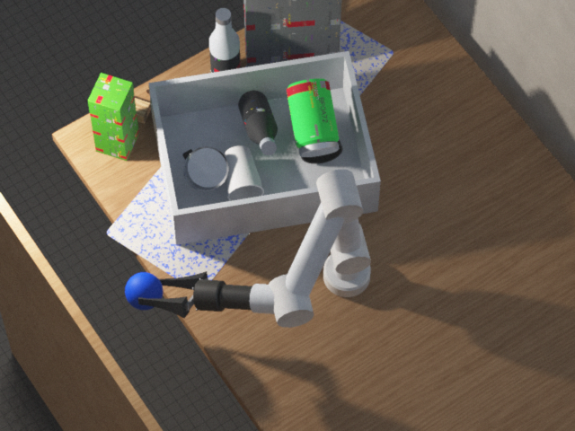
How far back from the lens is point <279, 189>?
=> Depth: 401 cm.
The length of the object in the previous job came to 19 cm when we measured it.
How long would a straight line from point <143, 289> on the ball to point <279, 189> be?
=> ~40 cm
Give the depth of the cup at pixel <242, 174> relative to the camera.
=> I'd estimate 395 cm.
